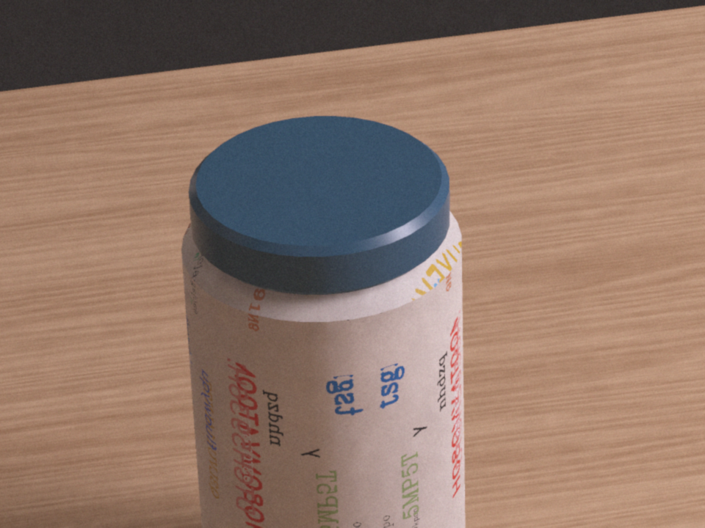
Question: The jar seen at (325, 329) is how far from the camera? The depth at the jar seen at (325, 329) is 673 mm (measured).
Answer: 673 mm

